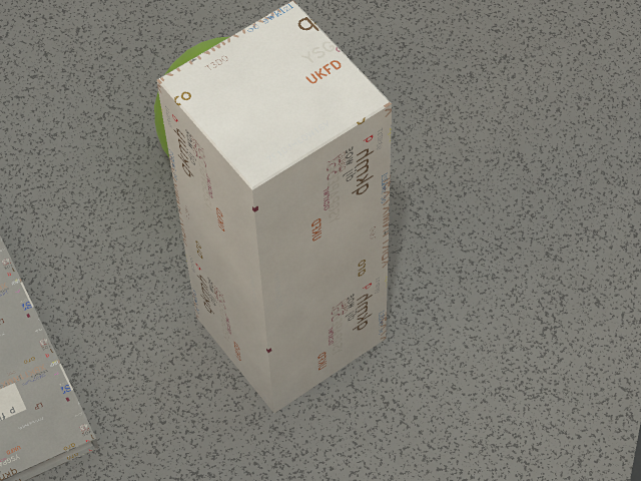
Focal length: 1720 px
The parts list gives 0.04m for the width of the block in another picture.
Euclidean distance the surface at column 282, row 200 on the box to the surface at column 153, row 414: 0.19m.
